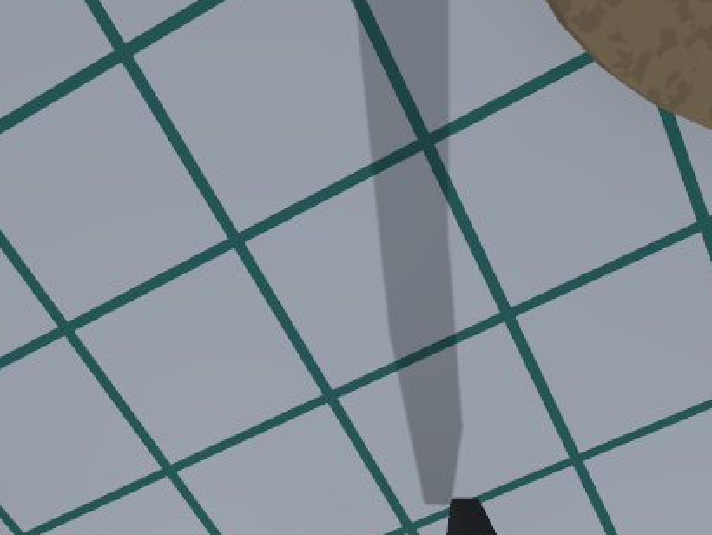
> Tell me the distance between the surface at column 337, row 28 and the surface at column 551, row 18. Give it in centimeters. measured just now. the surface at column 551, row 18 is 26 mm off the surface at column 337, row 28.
2.6 cm
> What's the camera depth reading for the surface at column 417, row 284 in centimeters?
12.1 cm
